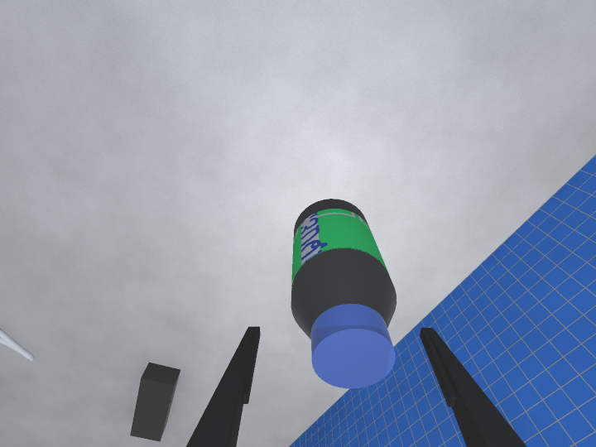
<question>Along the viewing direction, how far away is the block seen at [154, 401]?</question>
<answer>I'd estimate 25.7 centimeters.</answer>
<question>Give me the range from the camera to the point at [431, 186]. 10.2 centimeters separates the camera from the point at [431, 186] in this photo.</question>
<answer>10.2 centimeters from the camera.</answer>
